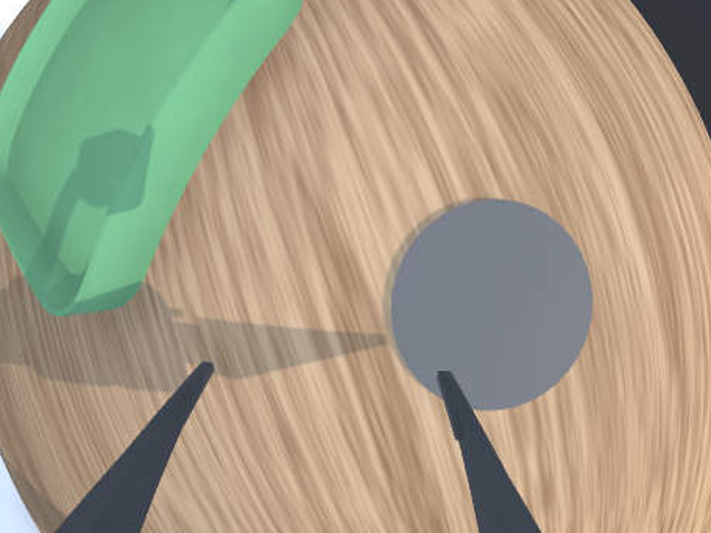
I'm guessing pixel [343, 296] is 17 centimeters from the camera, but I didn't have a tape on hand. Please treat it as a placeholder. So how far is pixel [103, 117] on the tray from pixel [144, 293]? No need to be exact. 14 centimeters
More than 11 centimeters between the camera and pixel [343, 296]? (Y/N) Y
